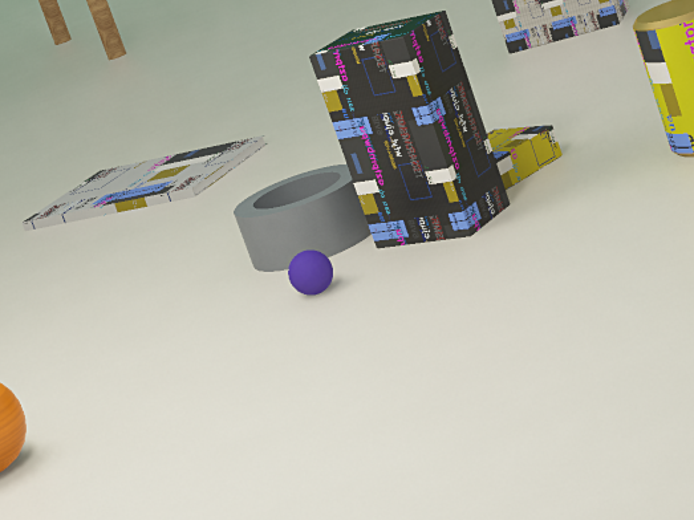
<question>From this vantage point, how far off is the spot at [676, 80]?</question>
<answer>About 1.61 meters from the camera.</answer>
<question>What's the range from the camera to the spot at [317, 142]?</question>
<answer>Maybe 2.13 meters.</answer>
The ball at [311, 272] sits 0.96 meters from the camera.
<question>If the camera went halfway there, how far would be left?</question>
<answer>It works out to 0.48 meters.</answer>
